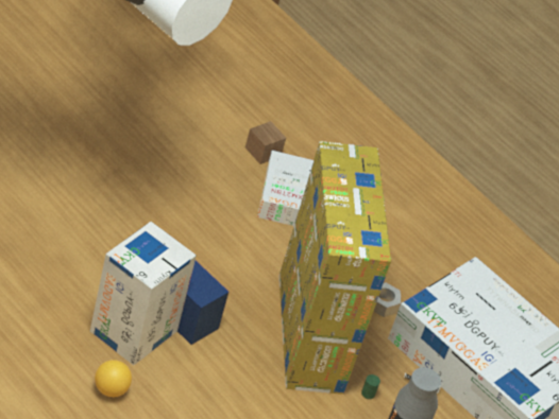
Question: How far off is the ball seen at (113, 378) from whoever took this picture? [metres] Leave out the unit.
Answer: 1.95

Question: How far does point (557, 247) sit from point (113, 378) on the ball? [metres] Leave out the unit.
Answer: 1.62

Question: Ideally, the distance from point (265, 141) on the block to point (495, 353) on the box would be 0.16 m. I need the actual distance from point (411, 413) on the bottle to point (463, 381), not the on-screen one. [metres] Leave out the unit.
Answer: 0.13

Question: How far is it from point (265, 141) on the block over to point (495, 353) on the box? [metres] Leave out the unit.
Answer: 0.39

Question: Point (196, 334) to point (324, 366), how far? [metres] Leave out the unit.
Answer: 0.14

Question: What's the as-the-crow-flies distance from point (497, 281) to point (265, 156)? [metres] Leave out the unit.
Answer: 0.32

